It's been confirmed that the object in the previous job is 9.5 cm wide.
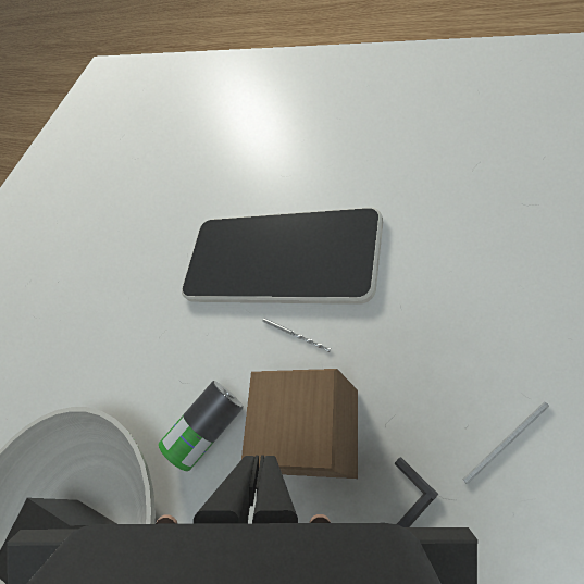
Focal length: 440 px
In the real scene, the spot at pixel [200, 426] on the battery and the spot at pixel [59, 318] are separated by 20.1 cm, point to point.
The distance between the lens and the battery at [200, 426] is 26.4 cm.
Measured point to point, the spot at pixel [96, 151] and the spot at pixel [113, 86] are 10.6 cm apart.
